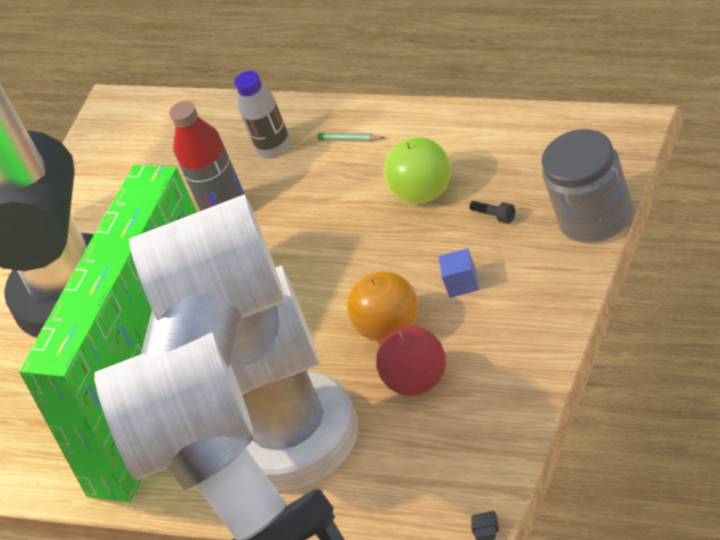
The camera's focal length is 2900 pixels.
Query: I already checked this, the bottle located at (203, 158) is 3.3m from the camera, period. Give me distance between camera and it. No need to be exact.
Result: 3.3m
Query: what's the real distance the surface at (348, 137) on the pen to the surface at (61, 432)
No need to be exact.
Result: 0.6m
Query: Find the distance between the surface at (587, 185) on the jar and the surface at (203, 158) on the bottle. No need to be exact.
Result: 0.5m
